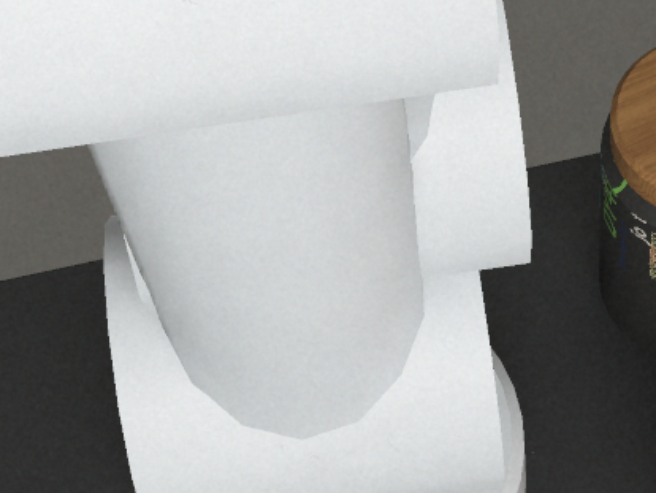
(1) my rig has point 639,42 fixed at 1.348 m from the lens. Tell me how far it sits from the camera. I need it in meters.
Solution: 1.348
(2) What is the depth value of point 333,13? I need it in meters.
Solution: 0.317
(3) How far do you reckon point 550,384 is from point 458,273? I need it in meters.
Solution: 0.117
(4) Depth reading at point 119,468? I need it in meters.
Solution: 0.612
